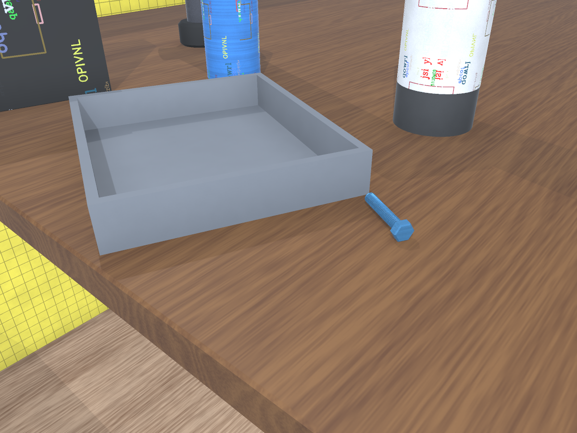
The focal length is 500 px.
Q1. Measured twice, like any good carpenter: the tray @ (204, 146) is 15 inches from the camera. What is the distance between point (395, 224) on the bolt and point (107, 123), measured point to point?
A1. 11 inches.

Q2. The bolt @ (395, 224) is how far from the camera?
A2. 11 inches.

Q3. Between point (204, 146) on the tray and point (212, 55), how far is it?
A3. 7 inches.

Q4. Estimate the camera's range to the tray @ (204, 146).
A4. 15 inches.

